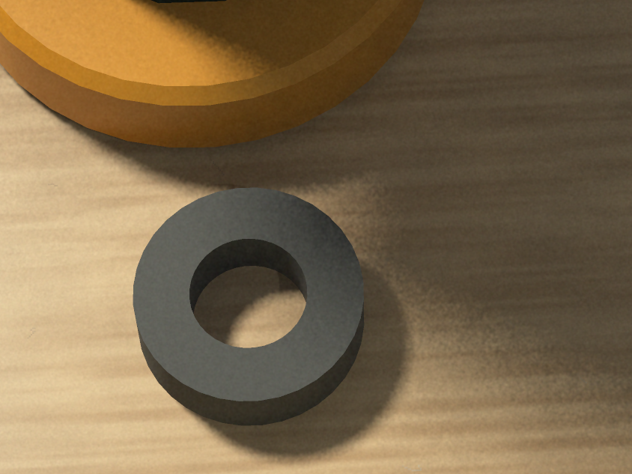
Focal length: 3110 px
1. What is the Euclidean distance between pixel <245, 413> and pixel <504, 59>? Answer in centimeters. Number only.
13
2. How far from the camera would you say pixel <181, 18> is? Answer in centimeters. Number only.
86
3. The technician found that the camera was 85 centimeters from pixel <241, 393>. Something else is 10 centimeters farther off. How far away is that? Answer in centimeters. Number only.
95
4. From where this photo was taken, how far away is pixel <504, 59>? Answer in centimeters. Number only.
91
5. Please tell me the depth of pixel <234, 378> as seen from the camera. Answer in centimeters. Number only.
85
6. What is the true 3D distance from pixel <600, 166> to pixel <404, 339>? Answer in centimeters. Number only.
8
